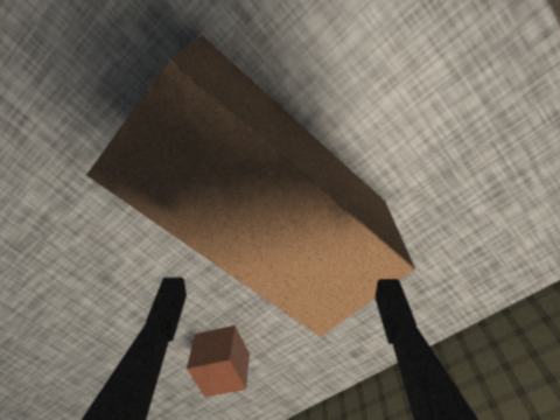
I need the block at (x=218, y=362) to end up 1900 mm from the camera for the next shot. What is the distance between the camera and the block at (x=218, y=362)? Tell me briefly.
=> About 319 mm from the camera.
